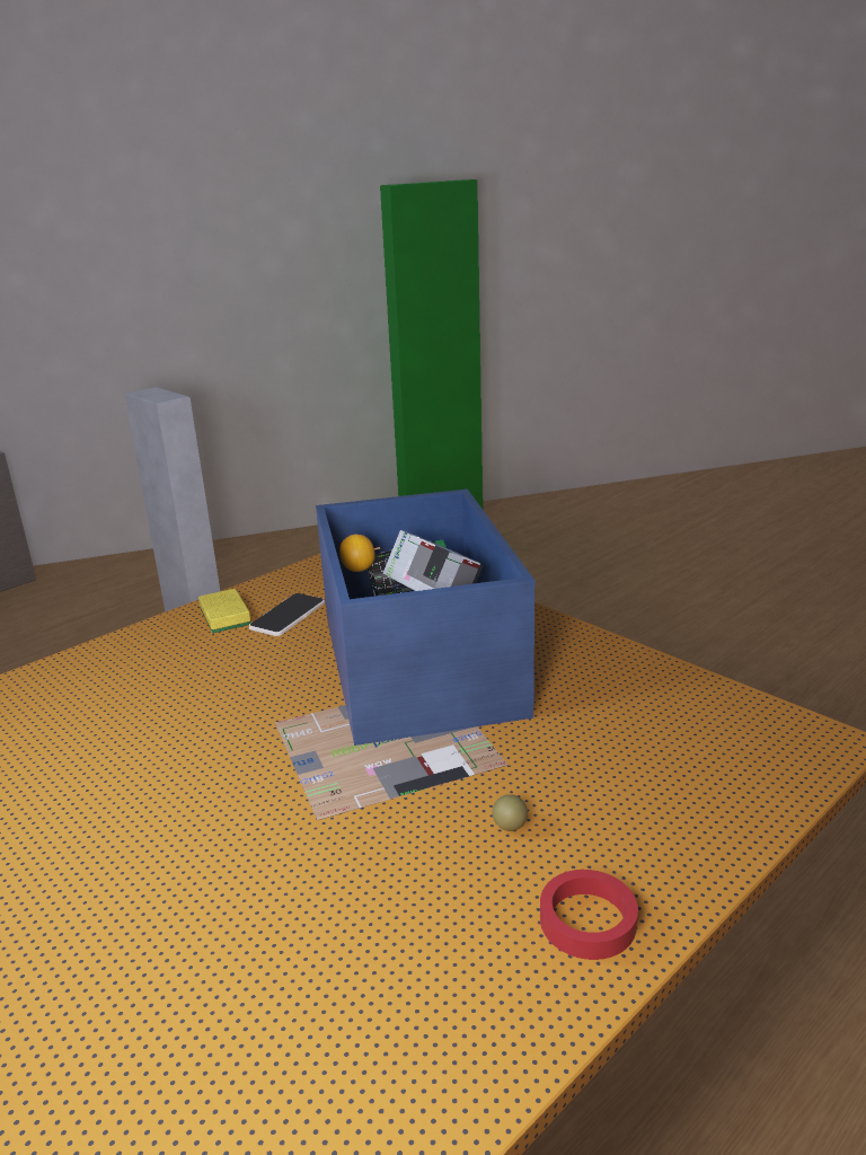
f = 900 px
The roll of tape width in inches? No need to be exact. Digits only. 4
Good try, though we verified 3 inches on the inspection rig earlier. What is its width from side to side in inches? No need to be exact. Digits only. 3
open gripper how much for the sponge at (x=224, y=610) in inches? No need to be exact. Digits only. 2
